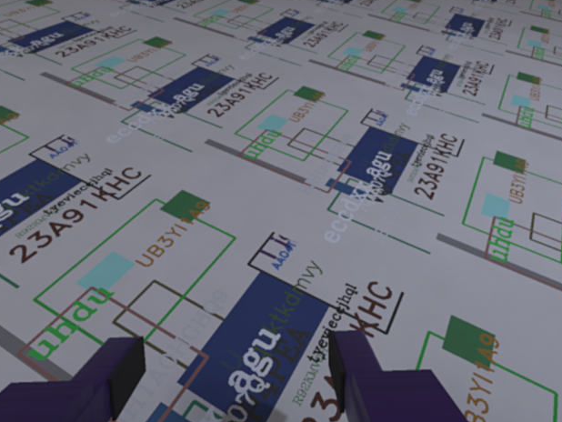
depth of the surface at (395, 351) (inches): 8
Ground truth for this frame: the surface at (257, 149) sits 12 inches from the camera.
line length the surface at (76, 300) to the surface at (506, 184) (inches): 12
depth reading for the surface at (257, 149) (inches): 12
